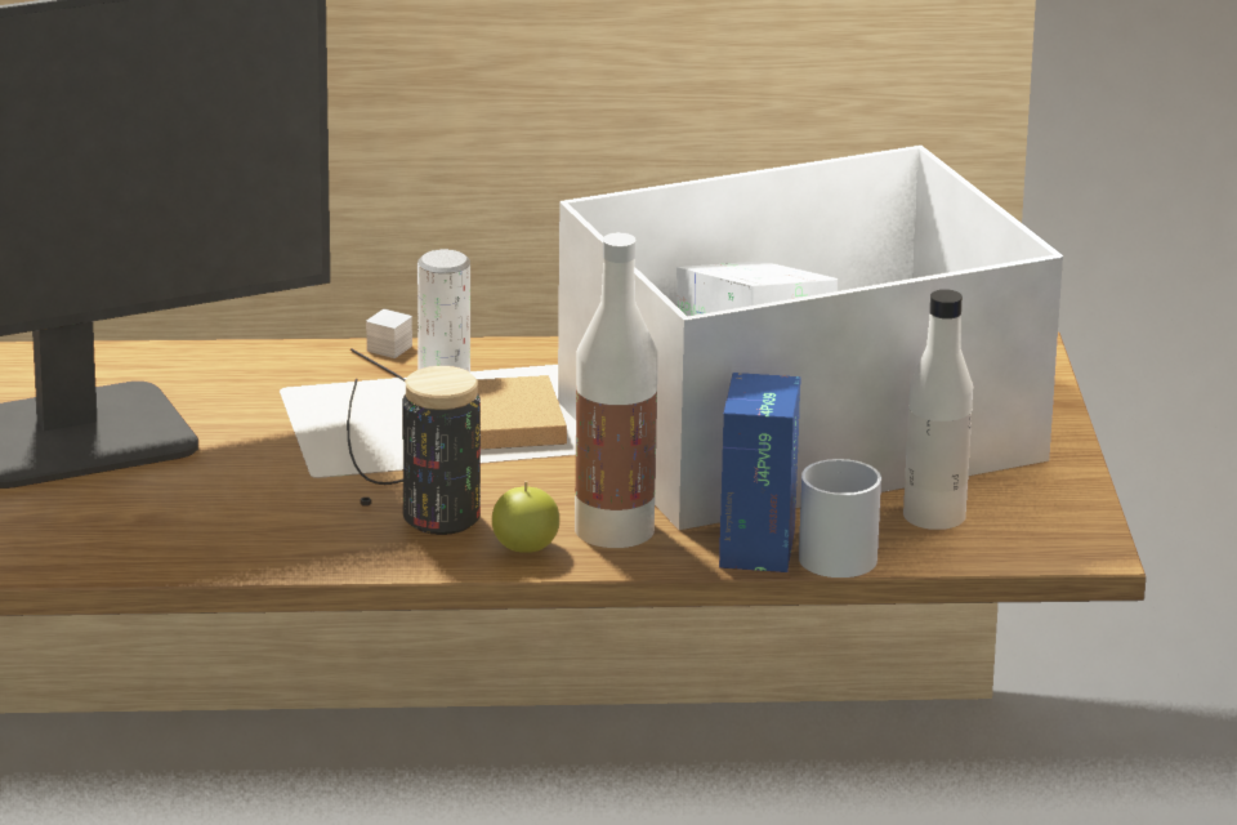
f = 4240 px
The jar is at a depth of 3.98 metres.
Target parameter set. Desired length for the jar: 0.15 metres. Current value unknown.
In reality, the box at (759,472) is 0.07 metres wide.
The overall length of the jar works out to 0.16 metres.
